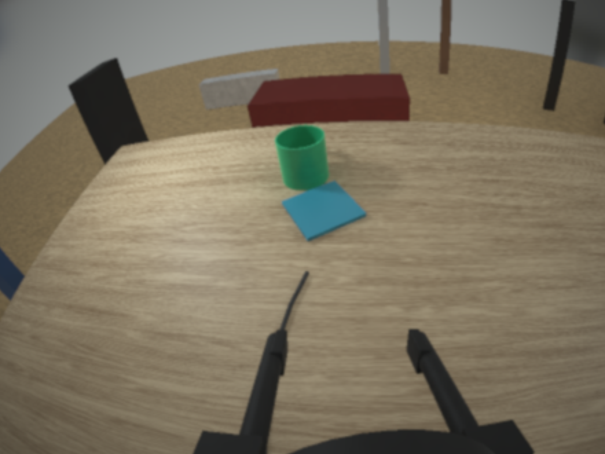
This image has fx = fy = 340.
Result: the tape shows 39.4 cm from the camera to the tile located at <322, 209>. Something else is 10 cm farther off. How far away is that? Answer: 49.4 cm
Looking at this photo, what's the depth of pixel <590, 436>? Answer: approximately 16.6 cm
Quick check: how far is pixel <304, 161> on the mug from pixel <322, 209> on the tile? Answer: approximately 6.2 cm
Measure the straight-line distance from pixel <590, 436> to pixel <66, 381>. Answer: approximately 49.3 cm
